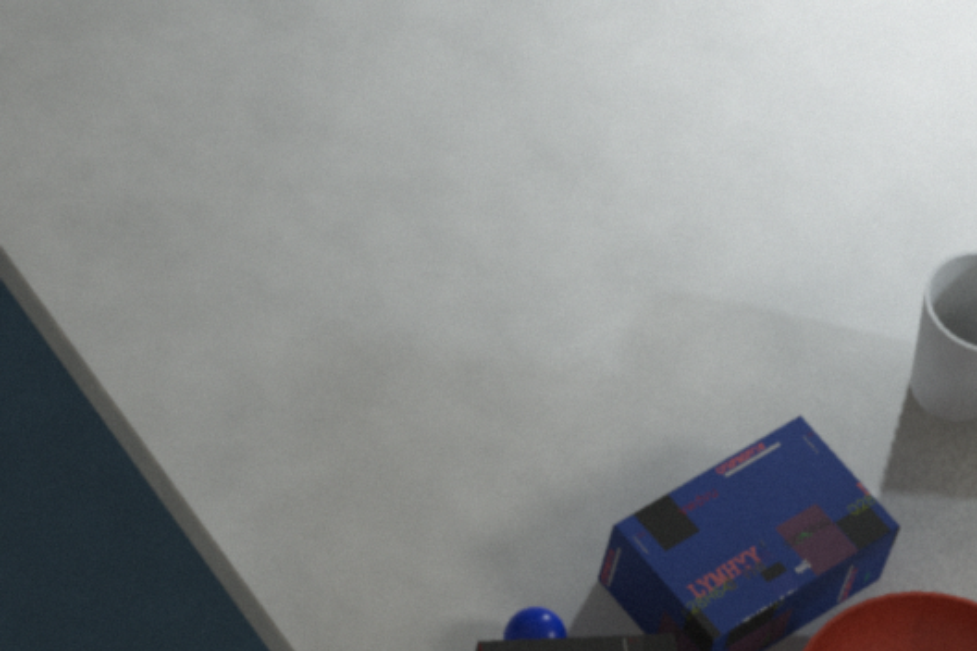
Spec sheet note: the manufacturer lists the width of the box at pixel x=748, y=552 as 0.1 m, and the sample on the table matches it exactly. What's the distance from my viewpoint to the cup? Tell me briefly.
The depth is 2.4 m.
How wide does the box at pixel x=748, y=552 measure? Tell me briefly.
0.1 m wide.
